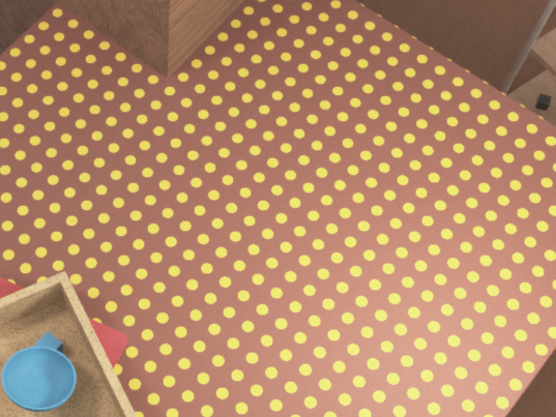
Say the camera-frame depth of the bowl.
The depth of the bowl is 1.58 m.
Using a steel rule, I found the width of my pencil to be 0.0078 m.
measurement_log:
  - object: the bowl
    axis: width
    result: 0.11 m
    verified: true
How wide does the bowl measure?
For the bowl, the width is 0.11 m.
